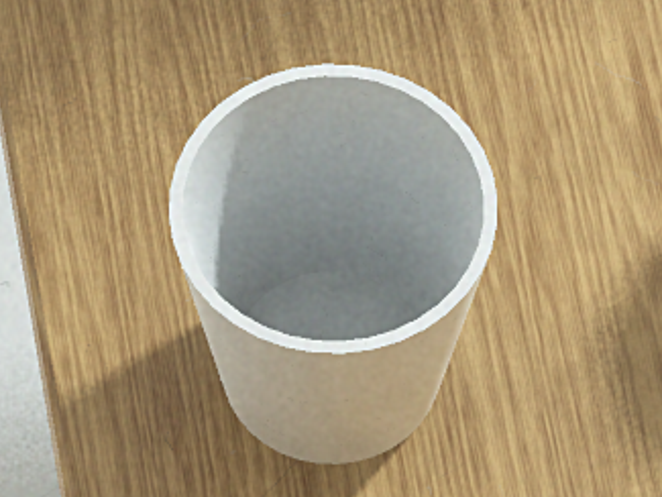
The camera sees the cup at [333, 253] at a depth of 1.6 meters.
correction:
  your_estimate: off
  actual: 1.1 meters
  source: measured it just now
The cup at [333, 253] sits 1.1 meters from the camera.
